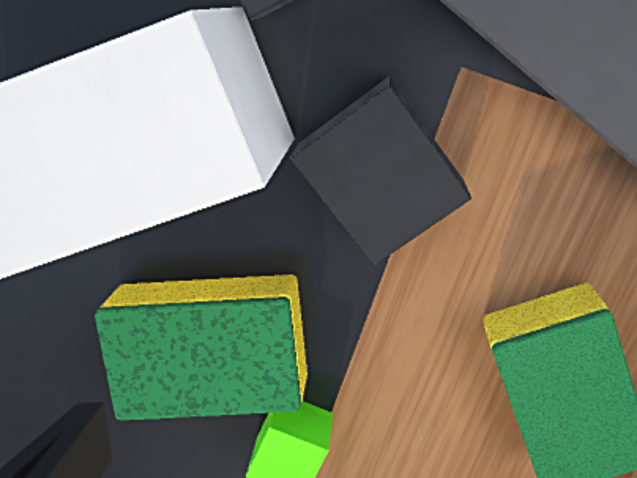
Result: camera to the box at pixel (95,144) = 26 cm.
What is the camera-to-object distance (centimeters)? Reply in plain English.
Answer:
Along the camera's viewing axis, the box at pixel (95,144) is 26 cm out.
